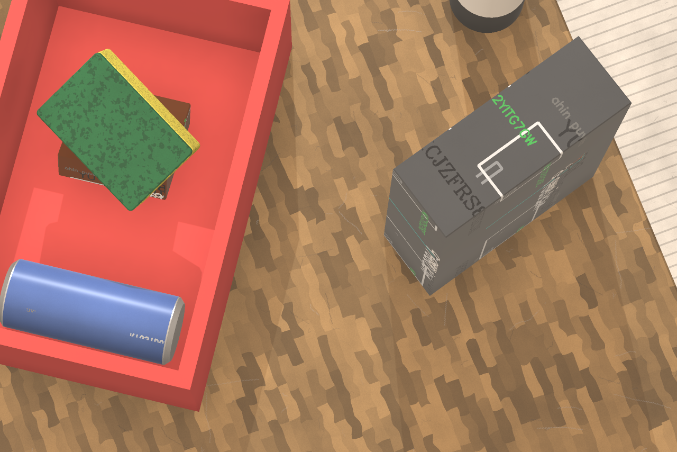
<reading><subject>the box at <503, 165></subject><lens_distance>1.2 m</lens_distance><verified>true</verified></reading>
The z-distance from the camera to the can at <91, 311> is 1.31 m.
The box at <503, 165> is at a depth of 1.2 m.
